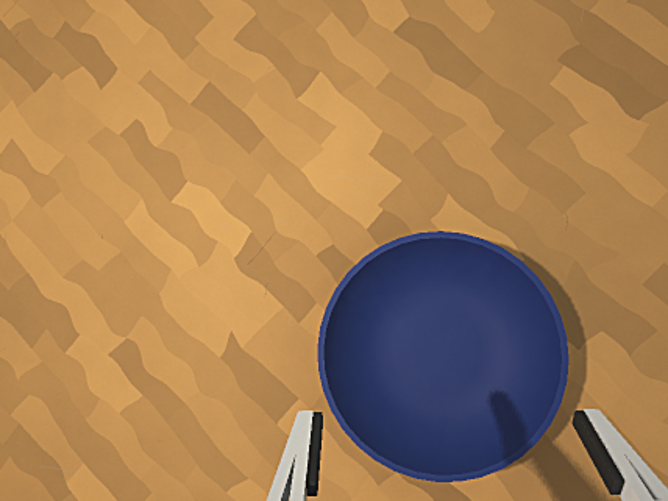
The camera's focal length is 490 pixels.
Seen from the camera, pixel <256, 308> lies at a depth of 266 millimetres.
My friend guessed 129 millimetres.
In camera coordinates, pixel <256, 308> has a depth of 266 millimetres.
